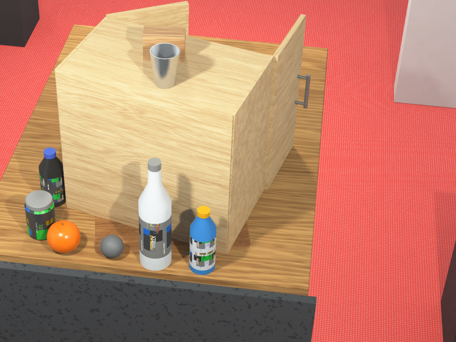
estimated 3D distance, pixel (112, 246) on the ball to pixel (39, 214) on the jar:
0.19 metres.
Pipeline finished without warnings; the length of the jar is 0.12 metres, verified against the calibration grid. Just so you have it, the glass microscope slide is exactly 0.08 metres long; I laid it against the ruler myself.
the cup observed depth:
2.15 metres.
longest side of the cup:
0.1 metres.
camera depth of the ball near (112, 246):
2.33 metres.
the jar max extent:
0.12 metres.
